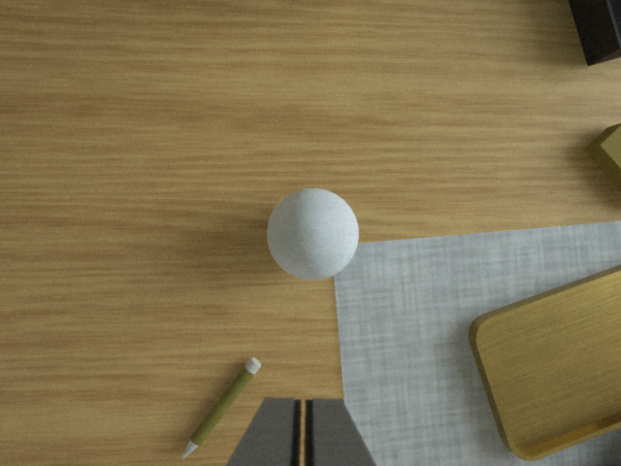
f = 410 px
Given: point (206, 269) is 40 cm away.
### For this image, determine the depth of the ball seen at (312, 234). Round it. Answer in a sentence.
The z-distance from the camera to the ball seen at (312, 234) is 33 cm.

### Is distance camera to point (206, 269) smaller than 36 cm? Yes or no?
No

